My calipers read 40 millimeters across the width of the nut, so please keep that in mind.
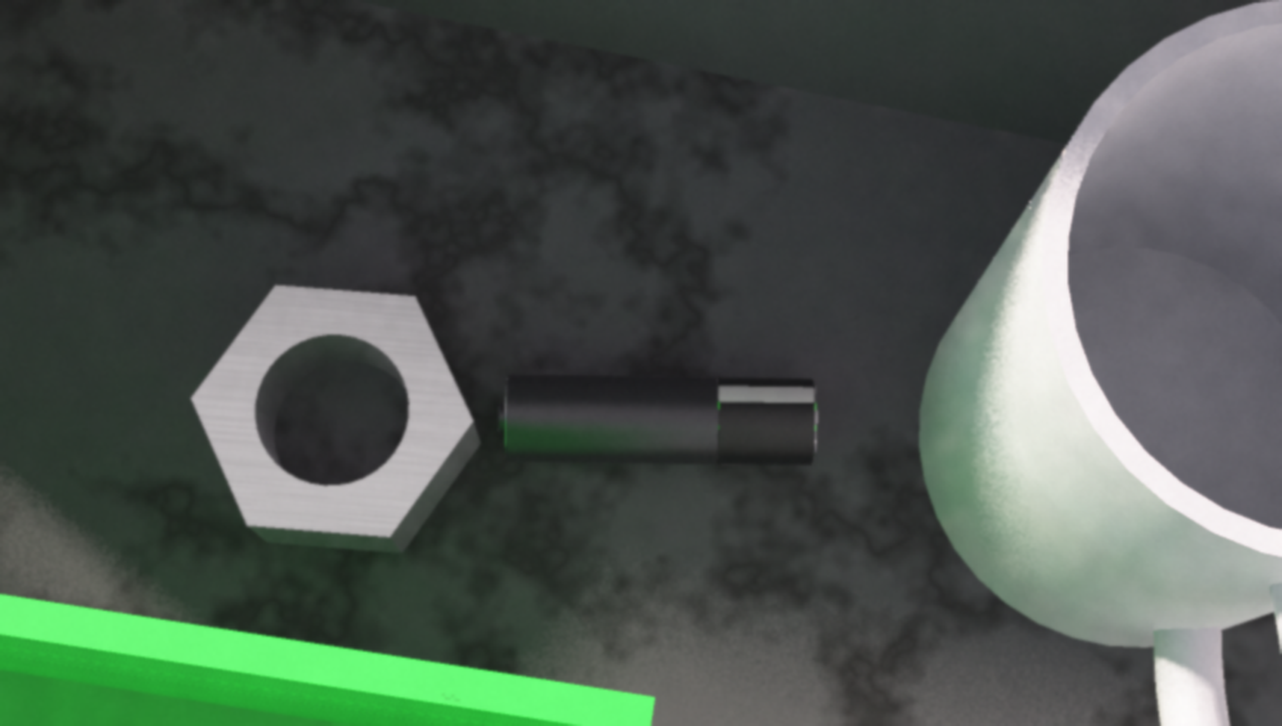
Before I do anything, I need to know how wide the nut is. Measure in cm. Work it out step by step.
Actual size = 4.0 cm (from the question)
Answer: 4.0 cm
